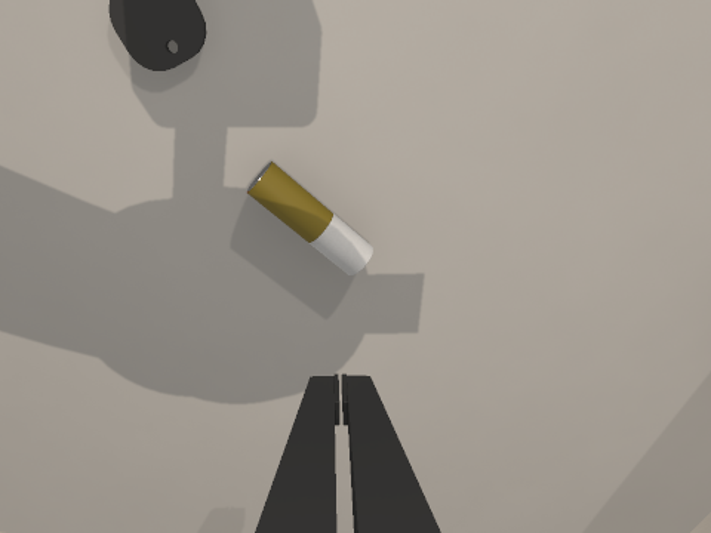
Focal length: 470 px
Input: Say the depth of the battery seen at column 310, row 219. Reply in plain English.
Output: Roughly 16.7 centimetres.
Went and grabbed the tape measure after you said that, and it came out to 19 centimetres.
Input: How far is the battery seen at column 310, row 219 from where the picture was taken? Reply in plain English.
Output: The stated value is 19 centimetres.
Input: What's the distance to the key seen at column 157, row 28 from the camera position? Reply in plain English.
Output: The depth is 16.6 centimetres.
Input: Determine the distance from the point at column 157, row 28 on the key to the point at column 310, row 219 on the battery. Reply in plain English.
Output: 8.8 centimetres
